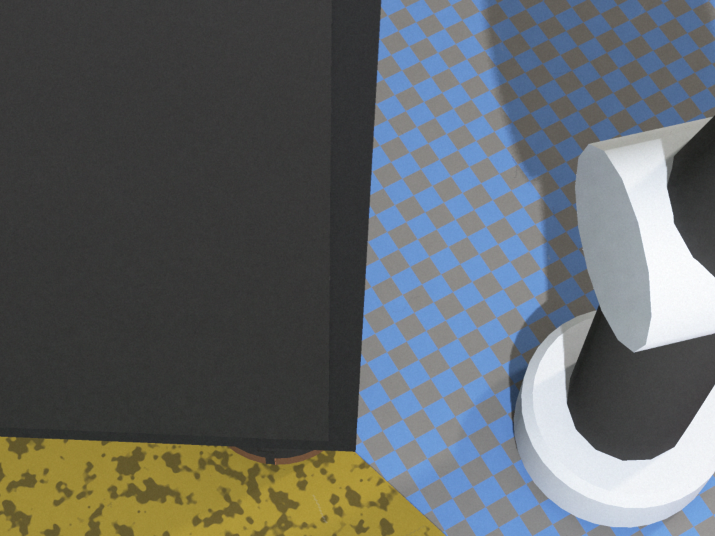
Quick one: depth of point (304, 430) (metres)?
Depth: 0.493 m.

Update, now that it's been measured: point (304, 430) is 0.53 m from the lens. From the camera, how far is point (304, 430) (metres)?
The stated value is 0.53 m.

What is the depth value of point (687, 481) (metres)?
0.641 m.

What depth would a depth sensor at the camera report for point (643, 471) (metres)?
The camera is 0.642 m from point (643, 471).

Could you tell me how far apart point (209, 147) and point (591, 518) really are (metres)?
I get 0.36 m.

